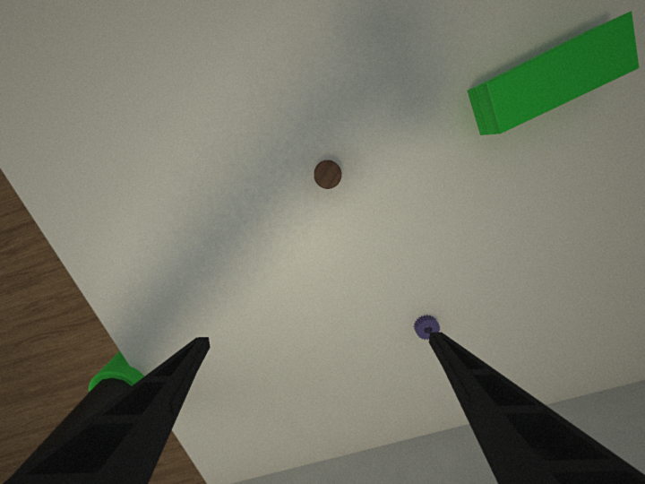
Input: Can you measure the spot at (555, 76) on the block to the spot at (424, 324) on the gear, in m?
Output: 0.352
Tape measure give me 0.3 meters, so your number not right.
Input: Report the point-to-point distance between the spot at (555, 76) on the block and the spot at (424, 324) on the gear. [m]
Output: 0.3
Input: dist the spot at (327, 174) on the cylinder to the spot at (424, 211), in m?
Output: 0.128
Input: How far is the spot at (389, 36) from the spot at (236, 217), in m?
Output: 0.256
